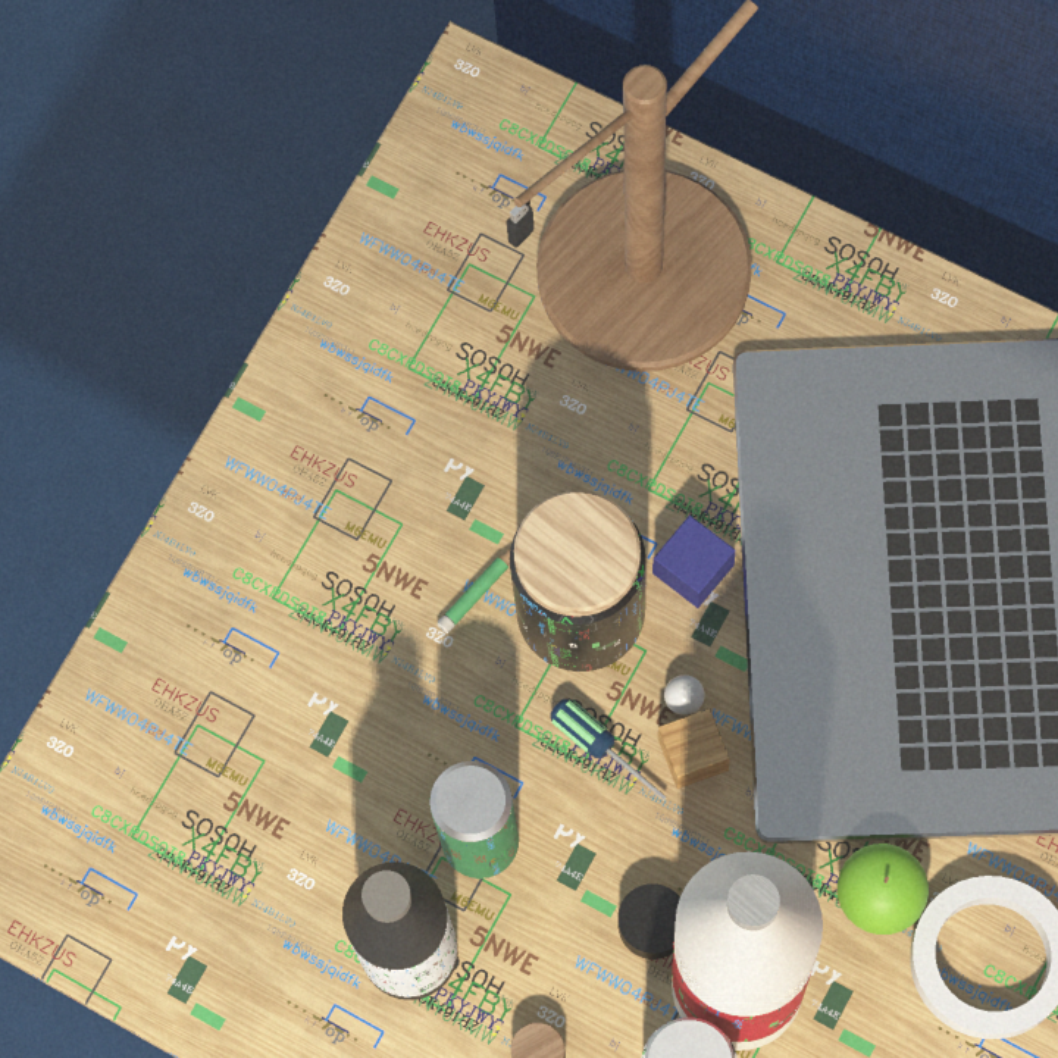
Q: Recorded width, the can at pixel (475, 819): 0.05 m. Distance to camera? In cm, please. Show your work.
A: True span = 5.0 cm (as stated)
Edges: (437, 831), (513, 808)
Span in pixels = sqrt((513 - 437)^2 + (831 - 808)^2) = 79 px
Focal length: about 3130 px
Distance = focal length * true span / span in pixels = 3130 * 5.0 / 79 = 198.1 cm
